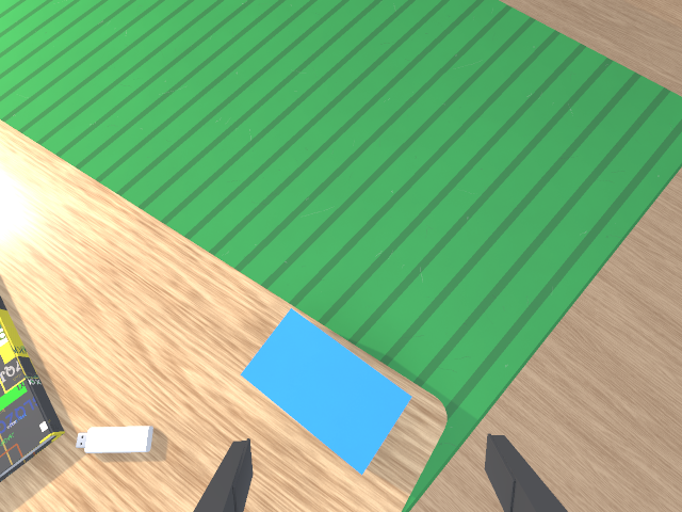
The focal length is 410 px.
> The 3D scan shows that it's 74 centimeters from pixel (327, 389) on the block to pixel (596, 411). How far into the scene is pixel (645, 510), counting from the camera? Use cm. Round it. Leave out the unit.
65
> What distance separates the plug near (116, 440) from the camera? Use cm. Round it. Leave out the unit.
18
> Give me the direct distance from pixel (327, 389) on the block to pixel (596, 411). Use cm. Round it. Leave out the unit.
74
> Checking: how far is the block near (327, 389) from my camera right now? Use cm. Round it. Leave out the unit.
16
